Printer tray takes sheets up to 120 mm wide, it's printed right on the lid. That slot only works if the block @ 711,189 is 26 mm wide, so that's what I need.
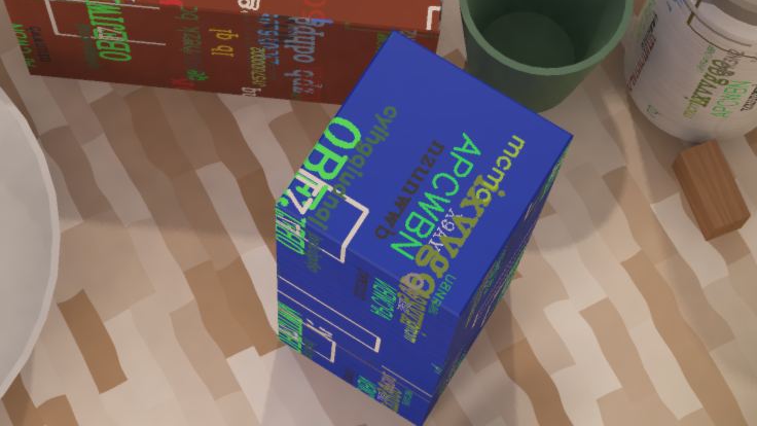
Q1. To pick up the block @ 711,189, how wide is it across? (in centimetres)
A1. About 2.2 centimetres

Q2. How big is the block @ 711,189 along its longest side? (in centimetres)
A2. About 3.8 centimetres

